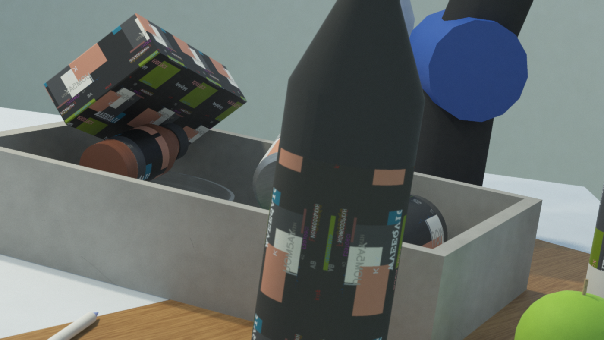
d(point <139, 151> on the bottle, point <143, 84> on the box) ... 5.1 cm
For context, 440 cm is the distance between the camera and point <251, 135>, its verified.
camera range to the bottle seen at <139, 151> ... 109.8 cm
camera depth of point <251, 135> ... 440 cm
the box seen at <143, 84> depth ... 110 cm
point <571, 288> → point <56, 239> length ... 43.3 cm
